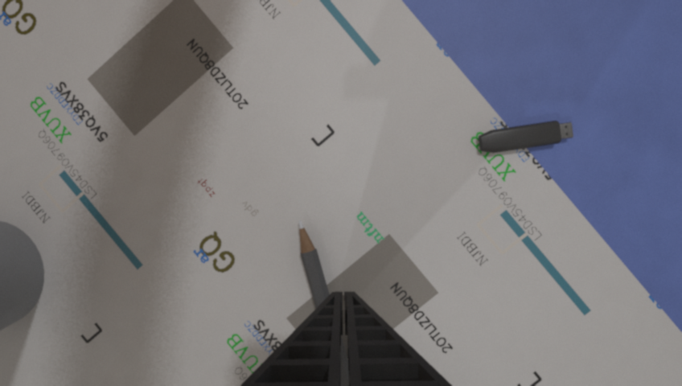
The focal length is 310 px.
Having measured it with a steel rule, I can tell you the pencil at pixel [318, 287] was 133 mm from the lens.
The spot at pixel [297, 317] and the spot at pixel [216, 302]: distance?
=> It comes to 37 mm.
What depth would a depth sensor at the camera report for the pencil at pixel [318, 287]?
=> It's 133 mm away.
